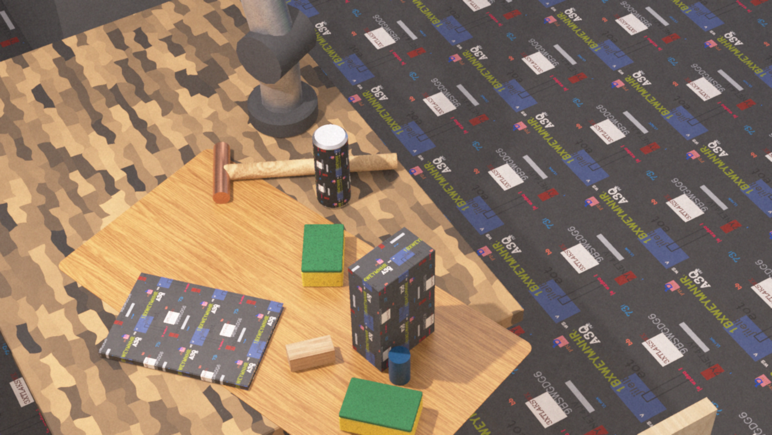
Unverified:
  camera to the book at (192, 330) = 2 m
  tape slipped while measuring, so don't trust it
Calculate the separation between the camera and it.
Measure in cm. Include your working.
True span ≈ 22.2 cm
Edge pixels: (119, 313), (266, 347)
Apparent span = √((266 - 119)² + (347 - 313)²) = 151 px
Focal length ≈ 1370 px
Distance from the camera = focal length × true span / apparent span = 1370 × 22.2 / 151 = 201.4 cm
